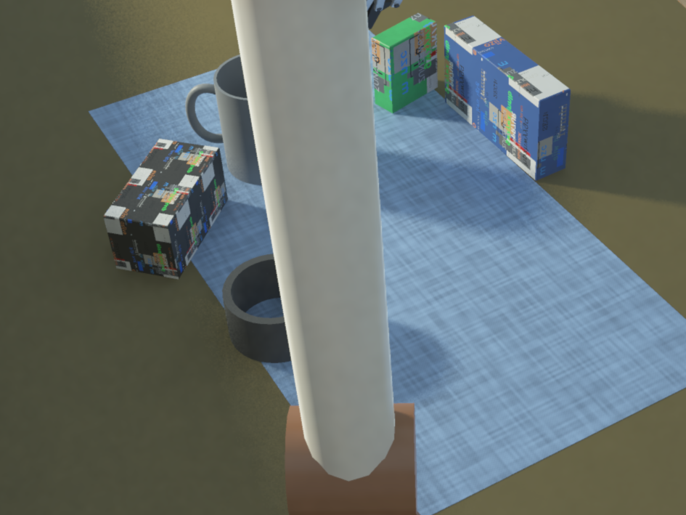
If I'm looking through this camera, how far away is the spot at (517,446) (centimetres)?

99.4

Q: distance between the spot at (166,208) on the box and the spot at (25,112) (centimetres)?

33.8

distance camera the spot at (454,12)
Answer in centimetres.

150.7

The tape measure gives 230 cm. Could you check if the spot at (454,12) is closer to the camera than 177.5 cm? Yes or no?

no

